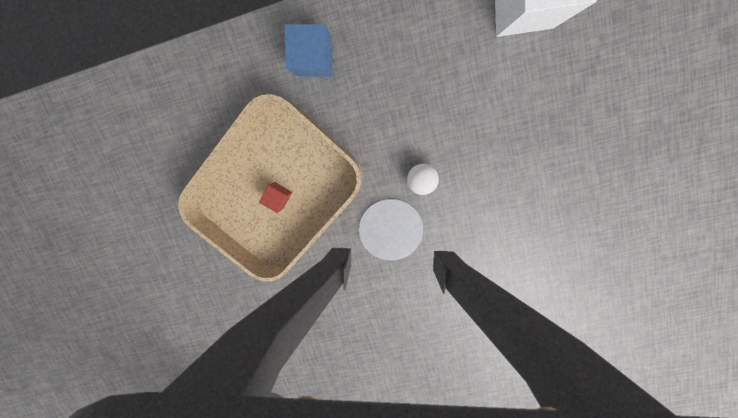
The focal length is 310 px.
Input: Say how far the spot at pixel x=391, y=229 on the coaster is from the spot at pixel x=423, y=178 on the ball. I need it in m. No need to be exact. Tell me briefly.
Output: Straight line: 0.09 m.
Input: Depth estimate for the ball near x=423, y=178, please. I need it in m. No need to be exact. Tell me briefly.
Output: Looks like 0.38 m.
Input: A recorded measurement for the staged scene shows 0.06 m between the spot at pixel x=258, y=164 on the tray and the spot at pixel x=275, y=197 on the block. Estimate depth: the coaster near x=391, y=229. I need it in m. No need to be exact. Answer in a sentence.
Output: The camera is 0.46 m from the coaster near x=391, y=229.
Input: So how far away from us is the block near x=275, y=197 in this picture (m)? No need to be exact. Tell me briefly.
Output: 0.42 m.
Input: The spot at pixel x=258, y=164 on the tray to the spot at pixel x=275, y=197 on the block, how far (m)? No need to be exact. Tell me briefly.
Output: 0.06 m
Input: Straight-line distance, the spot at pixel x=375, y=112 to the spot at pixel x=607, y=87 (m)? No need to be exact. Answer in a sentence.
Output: It comes to 0.3 m.
